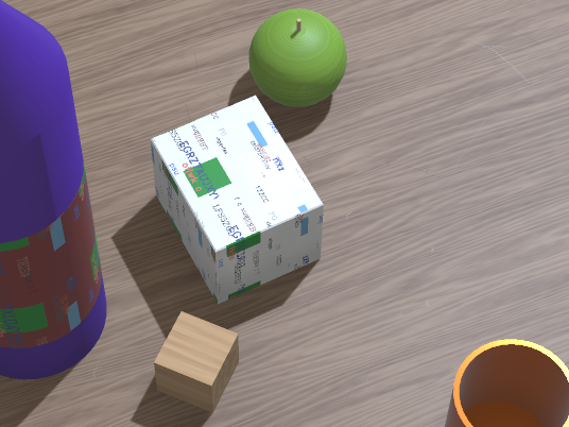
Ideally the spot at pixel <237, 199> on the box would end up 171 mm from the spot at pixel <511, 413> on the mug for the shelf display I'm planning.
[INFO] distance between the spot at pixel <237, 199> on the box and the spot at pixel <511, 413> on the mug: 199 mm
